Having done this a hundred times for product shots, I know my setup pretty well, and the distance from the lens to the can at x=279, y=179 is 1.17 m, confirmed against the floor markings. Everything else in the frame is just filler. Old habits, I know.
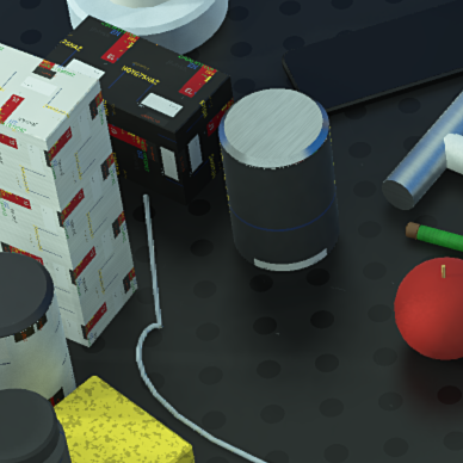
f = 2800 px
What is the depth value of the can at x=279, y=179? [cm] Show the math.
Distance from the camera ≈ 117.0 cm (from the question)
No estimate is needed, so the answer is 117.0 cm.
